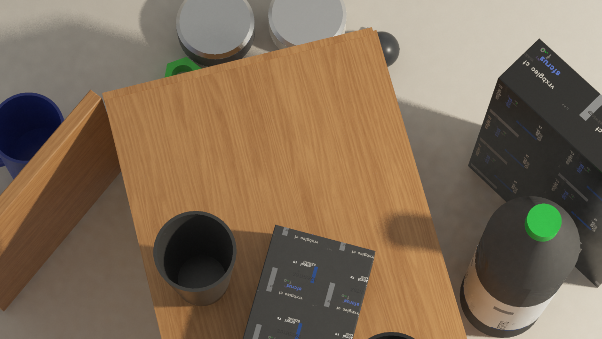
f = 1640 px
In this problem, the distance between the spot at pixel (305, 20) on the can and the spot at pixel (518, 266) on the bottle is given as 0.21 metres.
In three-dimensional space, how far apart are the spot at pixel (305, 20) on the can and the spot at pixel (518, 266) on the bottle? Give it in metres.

0.21 metres

